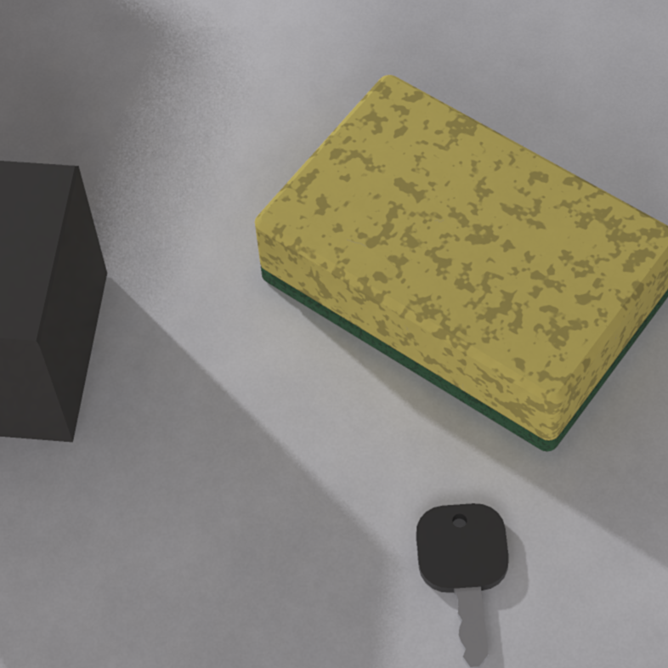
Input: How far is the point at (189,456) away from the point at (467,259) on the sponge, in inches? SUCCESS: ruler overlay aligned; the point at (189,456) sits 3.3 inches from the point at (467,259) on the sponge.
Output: 3.3 inches
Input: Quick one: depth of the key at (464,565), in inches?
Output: 17 inches
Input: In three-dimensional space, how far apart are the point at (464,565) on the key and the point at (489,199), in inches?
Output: 3.6 inches
